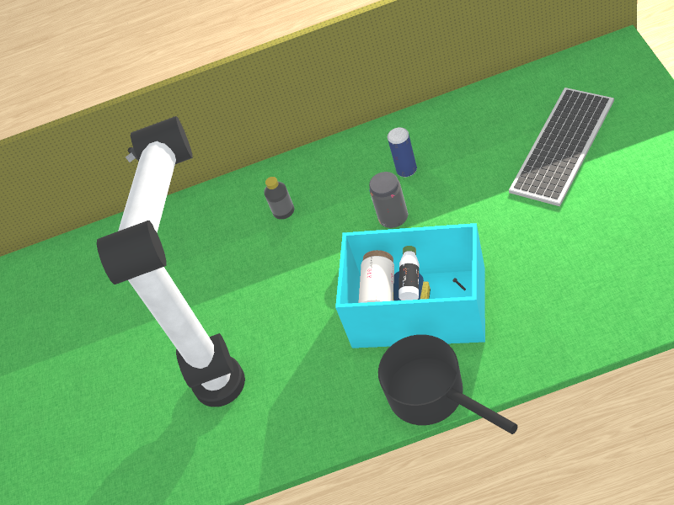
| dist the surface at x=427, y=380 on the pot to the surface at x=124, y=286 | 84 cm |
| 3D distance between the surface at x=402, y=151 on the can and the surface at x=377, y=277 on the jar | 40 cm |
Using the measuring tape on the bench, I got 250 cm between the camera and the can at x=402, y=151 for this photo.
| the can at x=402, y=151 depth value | 250 cm |
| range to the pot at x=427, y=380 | 222 cm |
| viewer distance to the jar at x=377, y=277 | 225 cm |
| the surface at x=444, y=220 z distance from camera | 247 cm |
